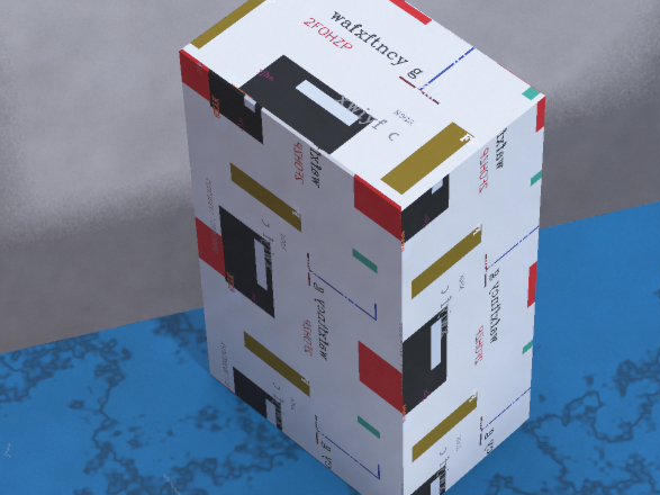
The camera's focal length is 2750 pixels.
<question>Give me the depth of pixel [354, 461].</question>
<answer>91.3 centimeters.</answer>
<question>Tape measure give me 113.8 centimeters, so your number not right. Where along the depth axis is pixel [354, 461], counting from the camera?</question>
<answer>113.8 centimeters.</answer>
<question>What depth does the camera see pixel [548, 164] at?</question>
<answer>173.6 centimeters.</answer>
